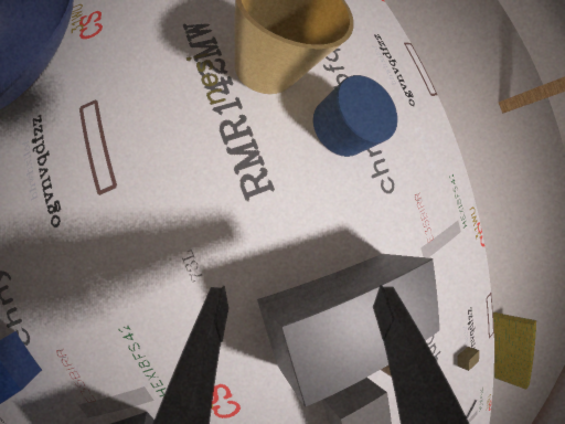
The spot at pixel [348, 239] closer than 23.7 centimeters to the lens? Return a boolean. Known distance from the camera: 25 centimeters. False
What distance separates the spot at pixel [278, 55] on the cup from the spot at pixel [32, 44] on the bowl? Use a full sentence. In the real scene, the spot at pixel [278, 55] on the cup and the spot at pixel [32, 44] on the bowl are separated by 27.6 centimeters, point to point.
